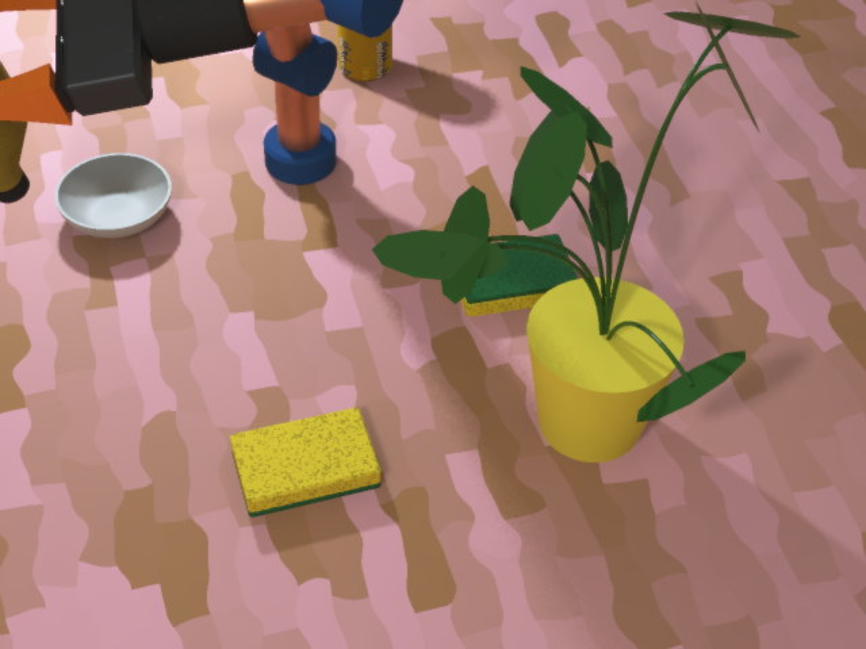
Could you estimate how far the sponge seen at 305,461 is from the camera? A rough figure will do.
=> 1.17 meters
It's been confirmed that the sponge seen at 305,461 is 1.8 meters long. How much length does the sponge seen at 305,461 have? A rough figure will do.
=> That 1.8 meters doesn't fit this picture. I'd estimate 0.11 meters.
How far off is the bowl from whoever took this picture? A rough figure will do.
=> 1.42 meters
